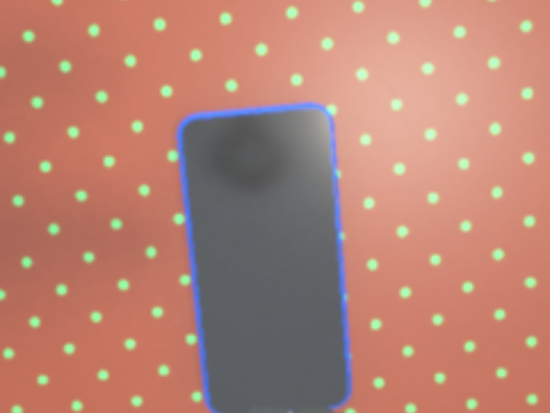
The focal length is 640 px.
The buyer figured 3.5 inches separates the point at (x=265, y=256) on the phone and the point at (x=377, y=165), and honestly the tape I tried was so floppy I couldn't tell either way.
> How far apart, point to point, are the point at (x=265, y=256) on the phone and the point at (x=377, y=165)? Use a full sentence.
The direct distance between the point at (x=265, y=256) on the phone and the point at (x=377, y=165) works out to 2.6 inches.
